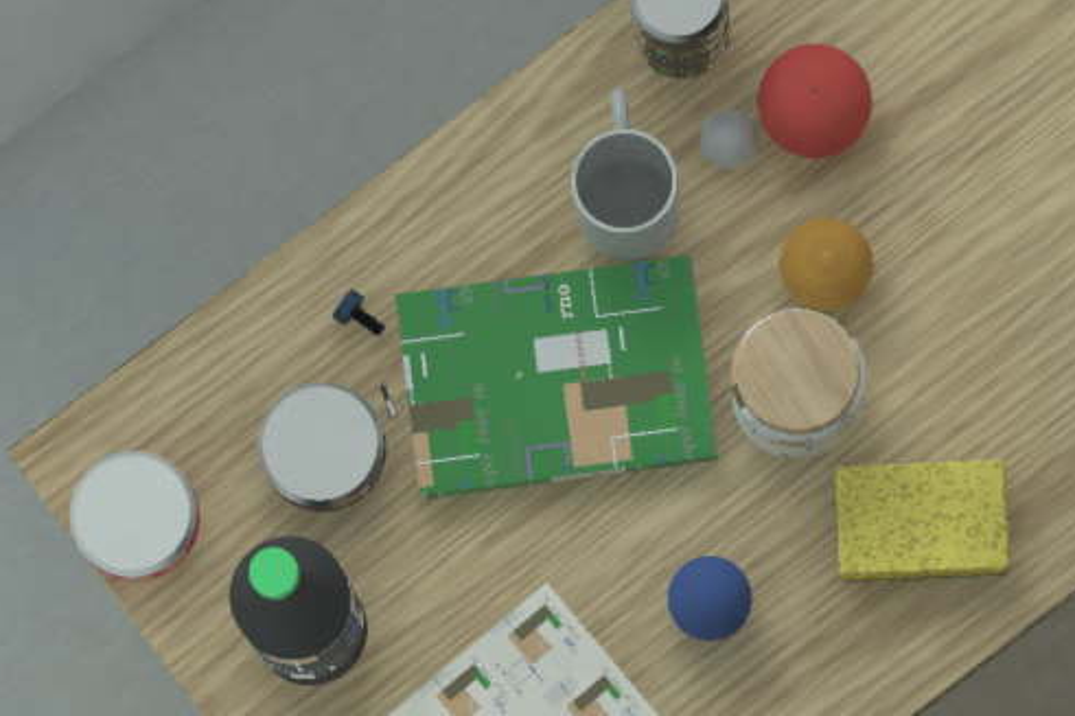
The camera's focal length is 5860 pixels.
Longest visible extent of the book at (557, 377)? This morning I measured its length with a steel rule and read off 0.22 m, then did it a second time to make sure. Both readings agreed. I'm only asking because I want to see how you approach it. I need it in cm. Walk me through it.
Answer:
True size ≈ 22.0 cm, as given
There's nothing to calculate: the length is 22.0 cm.
